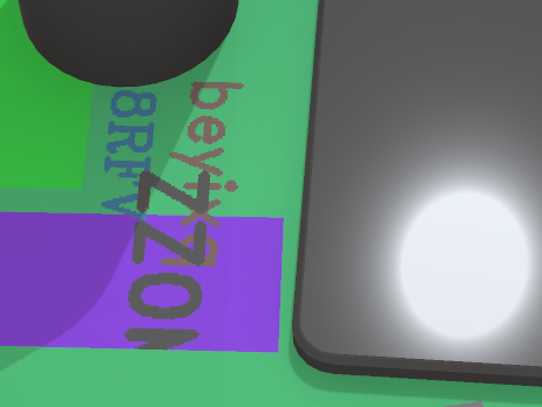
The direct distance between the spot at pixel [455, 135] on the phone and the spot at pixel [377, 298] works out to 5.1 centimeters.
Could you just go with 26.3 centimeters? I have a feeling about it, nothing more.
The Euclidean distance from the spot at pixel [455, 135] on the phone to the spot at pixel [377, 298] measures 5.1 centimeters.
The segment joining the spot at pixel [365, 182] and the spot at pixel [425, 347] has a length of 4.8 centimeters.
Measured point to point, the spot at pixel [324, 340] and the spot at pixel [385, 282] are 2.2 centimeters apart.
